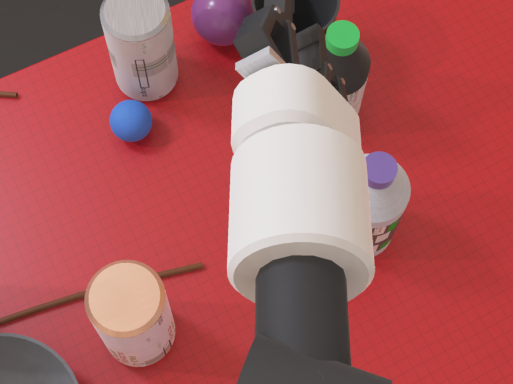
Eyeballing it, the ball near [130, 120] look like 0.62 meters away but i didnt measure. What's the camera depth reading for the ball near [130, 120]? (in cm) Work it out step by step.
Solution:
True size ≈ 4.2 cm
Edge pixels: (109, 120), (152, 120)
Apparent size = 152 - 109 = 43 px
Focal length ≈ 870 px
Distance from the camera = focal length × true size / apparent size = 870 × 4.2 / 43 = 85.0 cm
